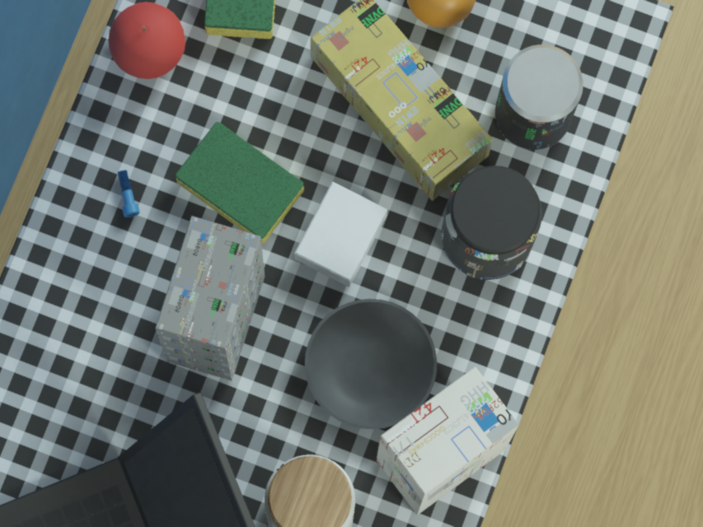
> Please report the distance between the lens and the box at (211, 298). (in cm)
218
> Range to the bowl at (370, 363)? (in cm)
234
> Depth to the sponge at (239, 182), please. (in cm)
235
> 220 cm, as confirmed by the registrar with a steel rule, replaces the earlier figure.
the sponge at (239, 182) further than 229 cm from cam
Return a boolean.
False
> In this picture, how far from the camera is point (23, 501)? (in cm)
215
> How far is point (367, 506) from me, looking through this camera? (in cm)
217
